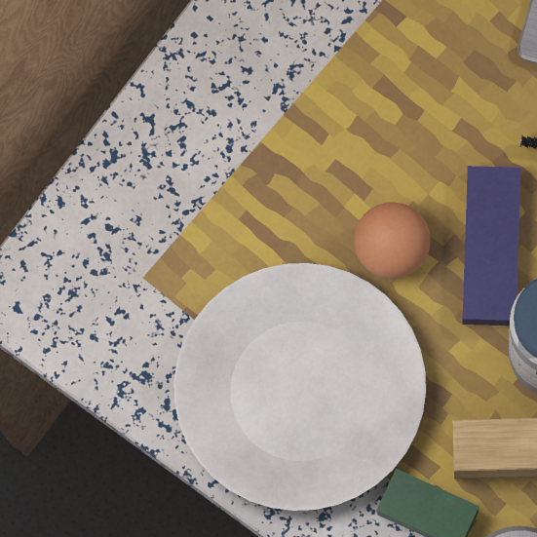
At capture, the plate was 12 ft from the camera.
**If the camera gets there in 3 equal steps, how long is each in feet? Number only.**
4

